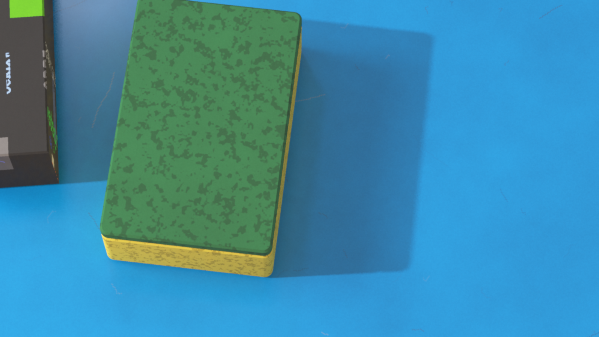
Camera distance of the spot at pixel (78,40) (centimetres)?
87.2 centimeters
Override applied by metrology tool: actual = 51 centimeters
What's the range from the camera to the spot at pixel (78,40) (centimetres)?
51 centimeters
